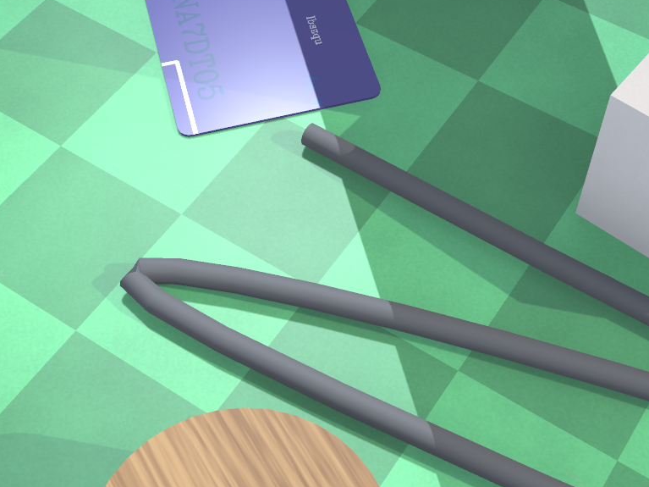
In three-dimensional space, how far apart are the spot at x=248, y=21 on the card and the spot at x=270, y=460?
Somewhere around 146 millimetres.
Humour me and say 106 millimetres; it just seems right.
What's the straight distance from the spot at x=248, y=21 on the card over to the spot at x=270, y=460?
It's about 146 millimetres.
